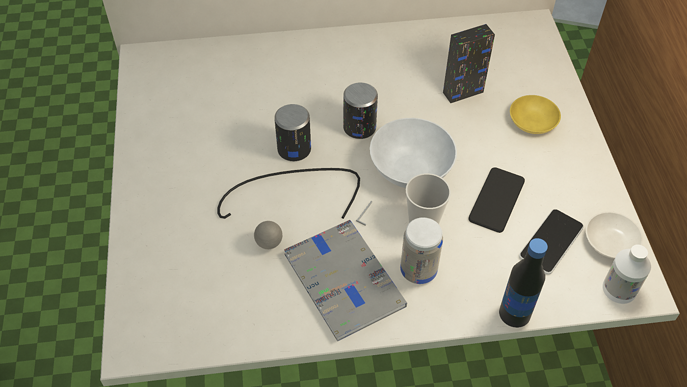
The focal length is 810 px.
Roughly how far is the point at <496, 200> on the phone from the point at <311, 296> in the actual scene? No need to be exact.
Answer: About 45 centimeters
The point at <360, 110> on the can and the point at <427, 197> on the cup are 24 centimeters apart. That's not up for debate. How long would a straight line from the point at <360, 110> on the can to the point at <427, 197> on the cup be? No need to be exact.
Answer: 24 centimeters
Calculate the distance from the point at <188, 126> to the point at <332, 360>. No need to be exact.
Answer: About 90 centimeters
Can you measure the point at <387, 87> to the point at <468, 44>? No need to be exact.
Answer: About 24 centimeters
